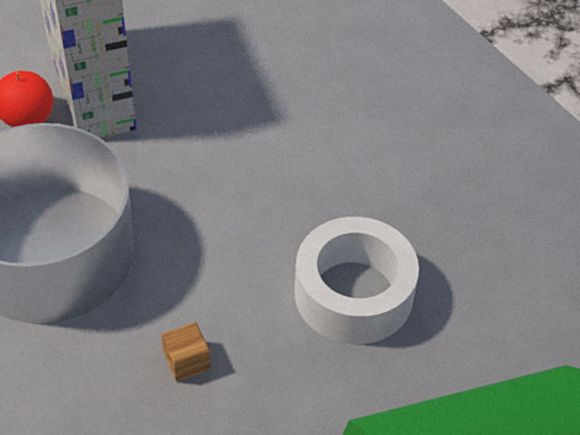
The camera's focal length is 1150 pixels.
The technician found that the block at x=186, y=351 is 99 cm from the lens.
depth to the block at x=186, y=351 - 99 cm
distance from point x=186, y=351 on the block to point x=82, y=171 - 22.7 cm
